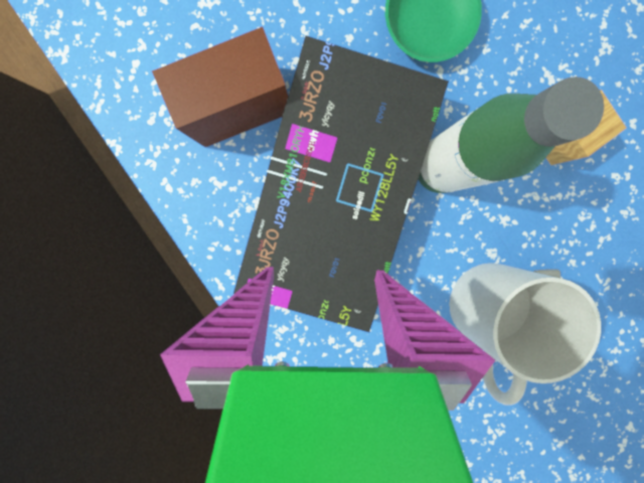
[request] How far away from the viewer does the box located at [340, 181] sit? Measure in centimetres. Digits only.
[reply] 25
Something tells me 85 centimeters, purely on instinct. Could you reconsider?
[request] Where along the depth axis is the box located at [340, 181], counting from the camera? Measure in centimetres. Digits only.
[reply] 25
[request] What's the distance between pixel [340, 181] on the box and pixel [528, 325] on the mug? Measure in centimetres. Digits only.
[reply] 24.2
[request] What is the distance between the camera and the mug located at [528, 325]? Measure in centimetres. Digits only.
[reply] 29.4
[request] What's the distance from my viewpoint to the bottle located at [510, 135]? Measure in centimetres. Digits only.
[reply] 16.5
